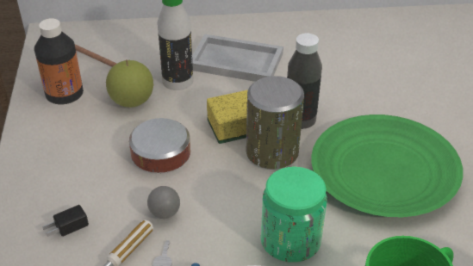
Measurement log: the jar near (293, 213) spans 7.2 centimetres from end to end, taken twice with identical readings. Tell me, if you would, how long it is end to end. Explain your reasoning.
Actual span ≈ 7.2 cm (given)
So the length is 7.2 cm.
